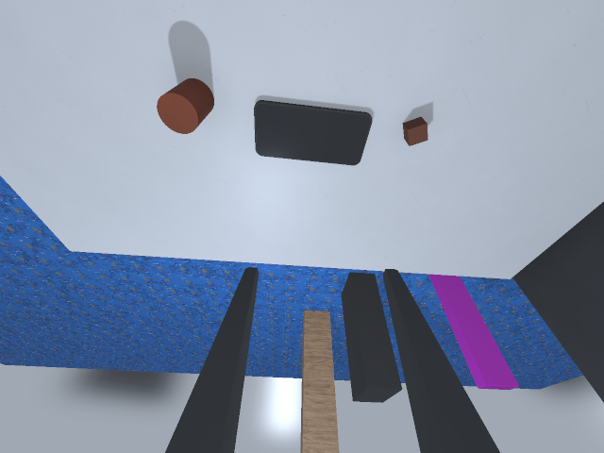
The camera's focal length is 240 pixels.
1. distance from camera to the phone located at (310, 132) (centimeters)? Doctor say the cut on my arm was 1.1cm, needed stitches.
31.3 cm
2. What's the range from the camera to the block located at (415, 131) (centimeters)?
29.5 cm
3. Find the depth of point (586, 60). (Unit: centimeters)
26 cm
